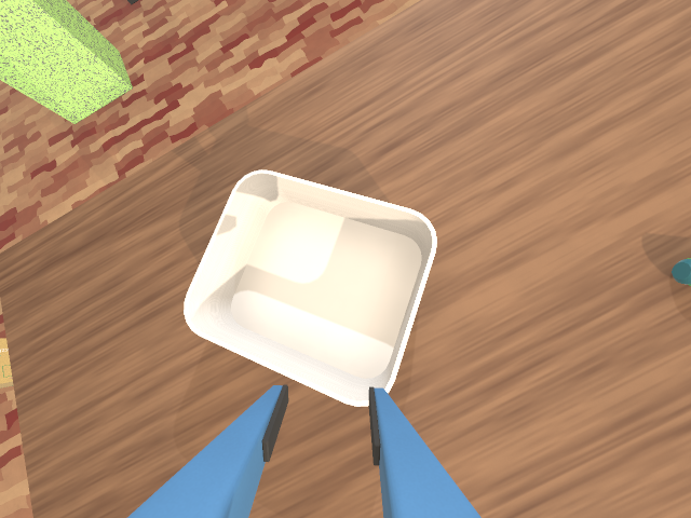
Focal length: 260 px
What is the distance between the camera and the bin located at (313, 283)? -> Looks like 243mm.
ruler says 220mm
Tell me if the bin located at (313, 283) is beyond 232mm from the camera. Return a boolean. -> false
